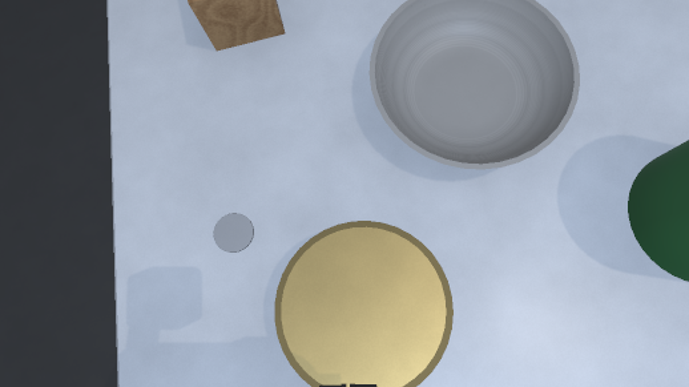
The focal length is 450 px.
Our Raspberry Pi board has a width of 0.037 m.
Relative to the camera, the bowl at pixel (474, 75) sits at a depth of 0.269 m.
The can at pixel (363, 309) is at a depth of 0.207 m.
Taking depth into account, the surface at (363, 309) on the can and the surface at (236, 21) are 0.18 m apart.
